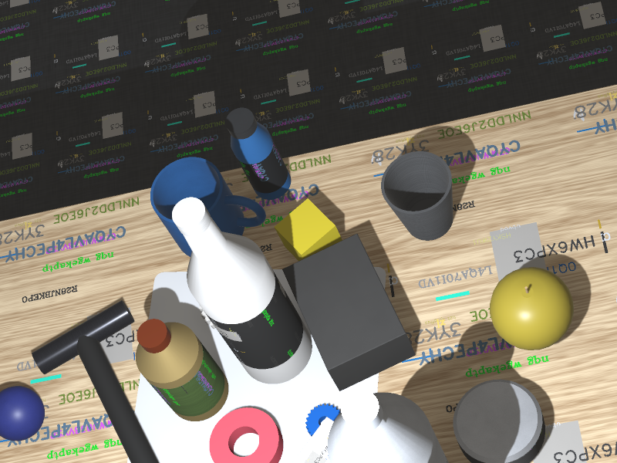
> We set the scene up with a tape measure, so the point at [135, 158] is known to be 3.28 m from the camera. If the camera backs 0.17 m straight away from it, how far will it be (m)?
3.45
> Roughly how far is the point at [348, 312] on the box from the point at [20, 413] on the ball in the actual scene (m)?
0.4
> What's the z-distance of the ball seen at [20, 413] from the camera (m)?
1.79
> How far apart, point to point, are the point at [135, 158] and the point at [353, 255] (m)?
1.57
